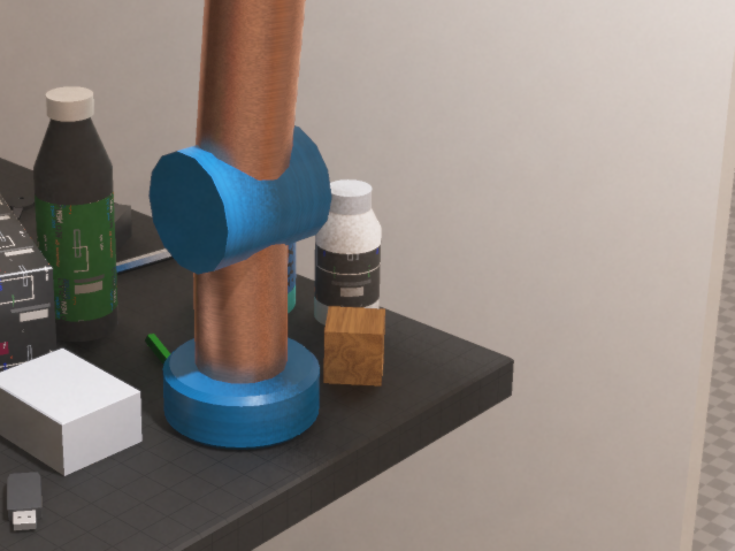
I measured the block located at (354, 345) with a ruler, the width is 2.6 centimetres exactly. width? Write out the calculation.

Physical size = 2.6 cm (given)
Answer: 2.6 cm
